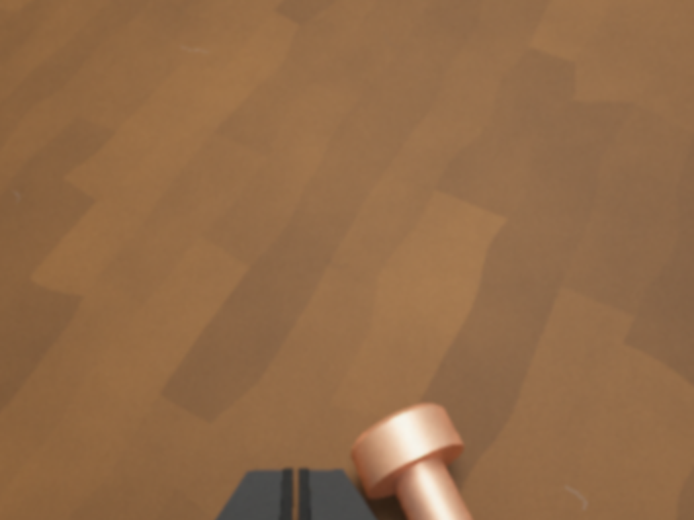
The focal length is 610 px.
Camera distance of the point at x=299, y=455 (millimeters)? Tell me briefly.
About 154 mm from the camera.
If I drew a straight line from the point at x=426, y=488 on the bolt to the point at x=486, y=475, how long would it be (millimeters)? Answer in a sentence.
It comes to 22 mm.
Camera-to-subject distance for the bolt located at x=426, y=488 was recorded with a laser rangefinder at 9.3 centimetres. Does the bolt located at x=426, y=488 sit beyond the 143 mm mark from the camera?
no
